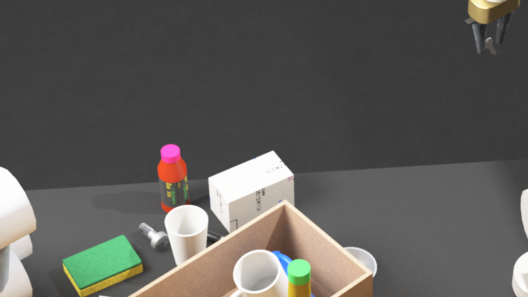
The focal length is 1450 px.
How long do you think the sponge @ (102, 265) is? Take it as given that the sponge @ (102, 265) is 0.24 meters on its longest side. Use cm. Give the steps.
Real size = 24.0 cm, as given
Answer: 24.0 cm
